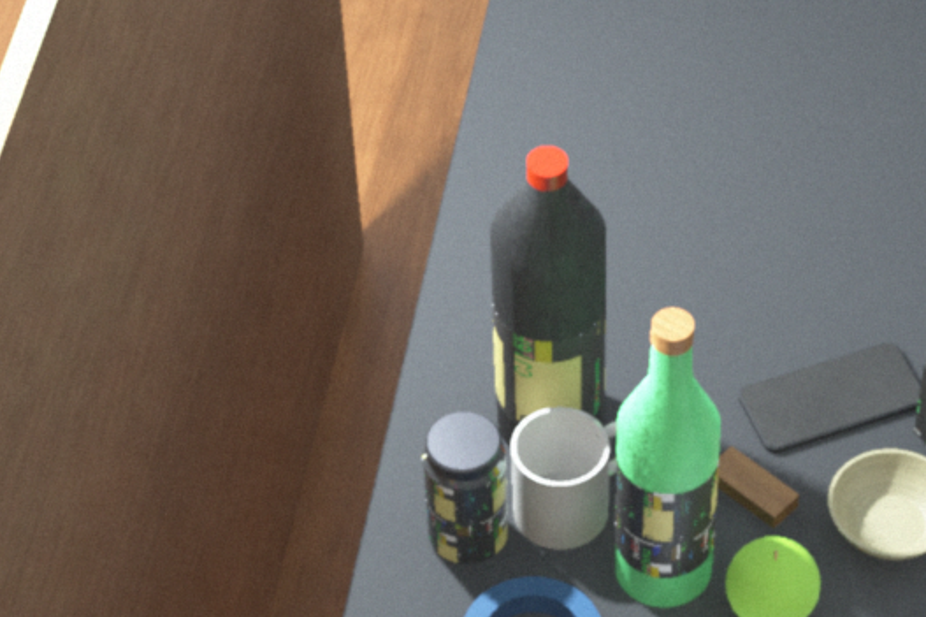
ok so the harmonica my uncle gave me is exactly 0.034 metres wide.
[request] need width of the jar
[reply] 0.06 metres
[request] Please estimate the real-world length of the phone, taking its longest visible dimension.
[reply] 0.14 metres
